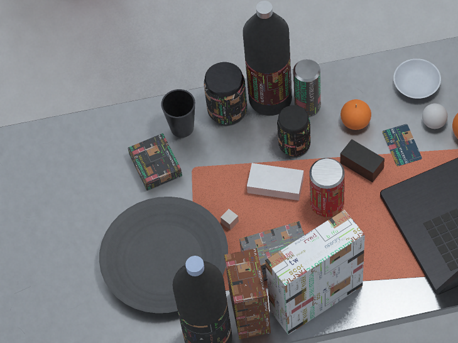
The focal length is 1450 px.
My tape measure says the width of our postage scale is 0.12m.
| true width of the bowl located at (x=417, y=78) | 0.1m. |
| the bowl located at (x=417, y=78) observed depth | 2.95m. |
